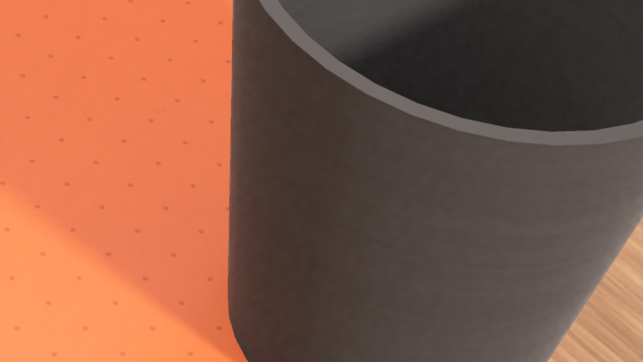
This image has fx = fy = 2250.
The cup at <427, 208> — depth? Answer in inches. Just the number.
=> 13.9
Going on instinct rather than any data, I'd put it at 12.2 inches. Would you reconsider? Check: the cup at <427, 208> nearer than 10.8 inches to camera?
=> No
